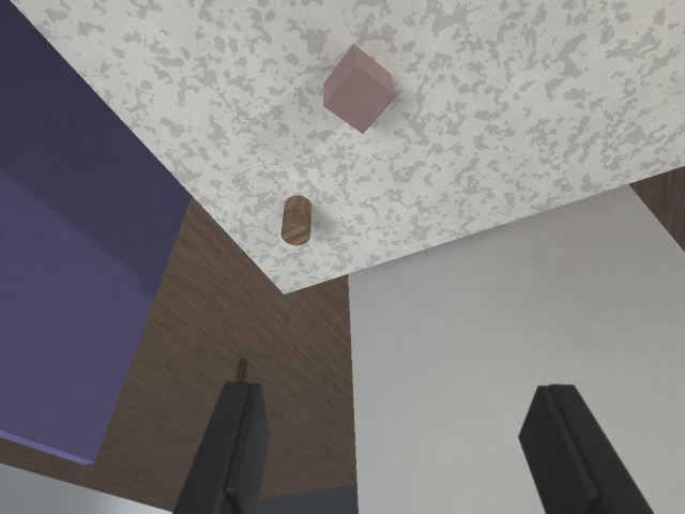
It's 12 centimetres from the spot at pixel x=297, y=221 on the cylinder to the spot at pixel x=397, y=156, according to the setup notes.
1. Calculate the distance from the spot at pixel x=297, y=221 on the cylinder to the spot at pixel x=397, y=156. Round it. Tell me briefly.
12 centimetres
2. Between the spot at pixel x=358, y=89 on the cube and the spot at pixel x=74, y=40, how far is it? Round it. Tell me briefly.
Straight line: 23 centimetres.
